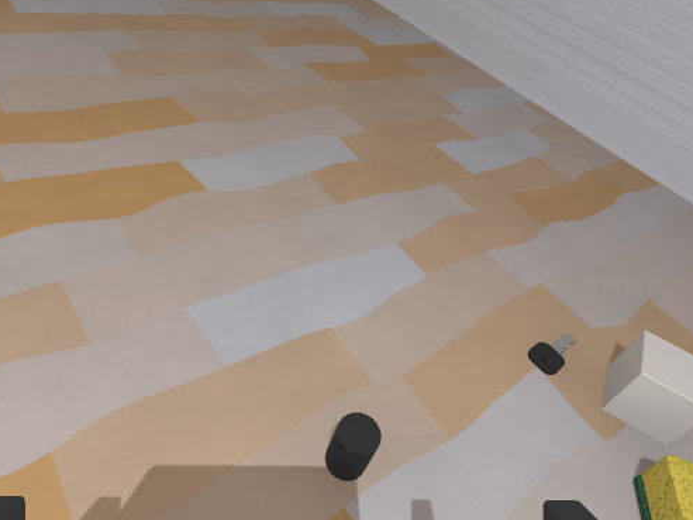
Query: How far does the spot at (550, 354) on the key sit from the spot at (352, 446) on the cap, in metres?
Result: 0.158
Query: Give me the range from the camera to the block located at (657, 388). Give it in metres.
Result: 0.261
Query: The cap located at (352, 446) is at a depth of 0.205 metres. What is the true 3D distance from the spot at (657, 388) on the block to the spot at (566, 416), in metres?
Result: 0.048
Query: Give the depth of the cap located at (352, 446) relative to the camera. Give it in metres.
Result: 0.205
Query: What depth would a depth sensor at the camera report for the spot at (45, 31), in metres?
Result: 0.455
